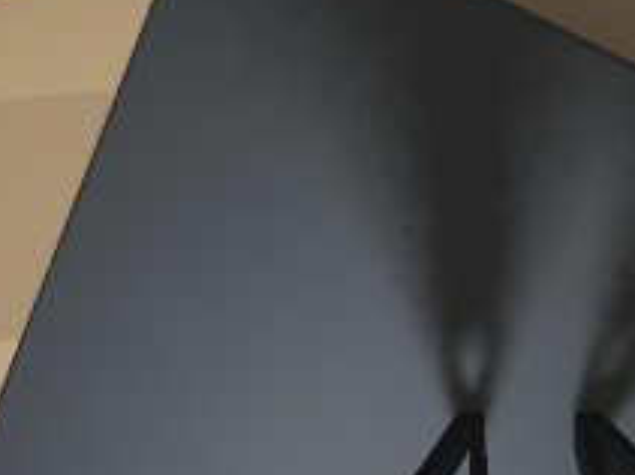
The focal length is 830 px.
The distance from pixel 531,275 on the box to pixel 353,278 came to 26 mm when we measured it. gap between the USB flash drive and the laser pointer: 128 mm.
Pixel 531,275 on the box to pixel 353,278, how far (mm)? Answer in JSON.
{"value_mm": 26}

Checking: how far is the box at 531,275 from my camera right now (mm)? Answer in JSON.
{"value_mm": 118}

